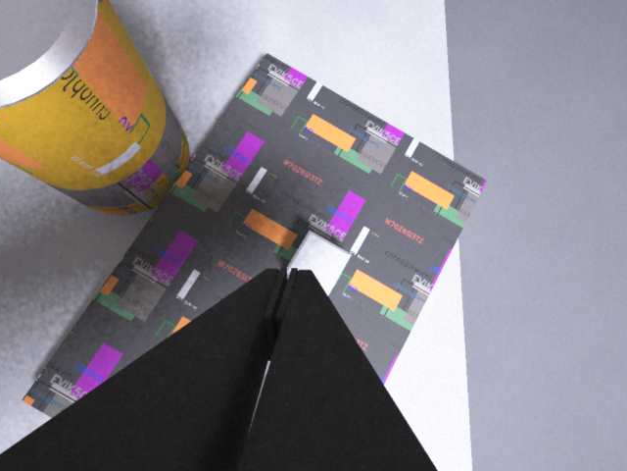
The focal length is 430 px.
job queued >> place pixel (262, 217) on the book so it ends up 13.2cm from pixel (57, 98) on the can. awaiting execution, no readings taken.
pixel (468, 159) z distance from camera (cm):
25.4
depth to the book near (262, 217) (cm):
22.2
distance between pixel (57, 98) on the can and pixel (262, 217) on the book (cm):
10.8
